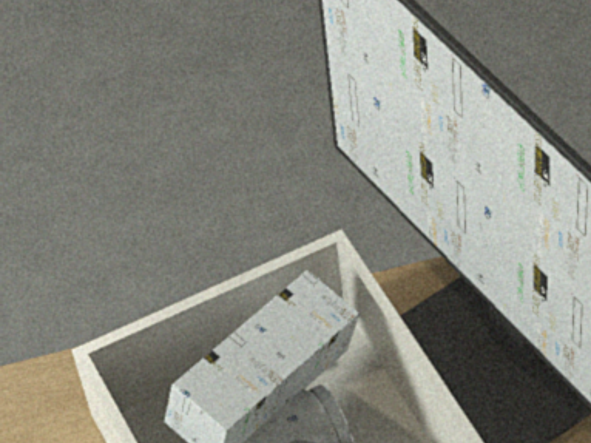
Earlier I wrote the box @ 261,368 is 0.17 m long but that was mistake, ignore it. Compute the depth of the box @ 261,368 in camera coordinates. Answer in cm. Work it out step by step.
Real span ≈ 20.7 cm
Endpoints: (183, 436), (339, 296)
Span in the image = √((339 - 183)² + (436 - 296)²) = 210 px
Focal length ≈ 2120 px
Distance from the camera = focal length · real span / span in the image = 2120 · 20.7 / 210 = 209.0 cm
